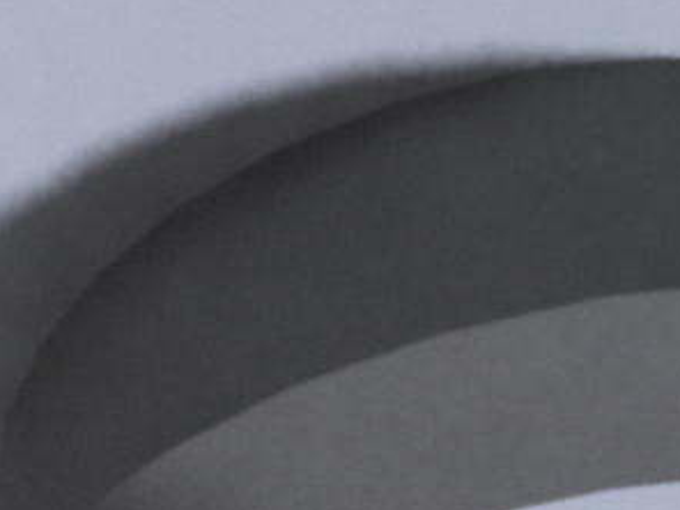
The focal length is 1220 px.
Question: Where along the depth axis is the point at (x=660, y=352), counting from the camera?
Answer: 7.8cm

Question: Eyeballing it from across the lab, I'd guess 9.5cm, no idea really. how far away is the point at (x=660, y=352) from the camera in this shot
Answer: 7.8cm

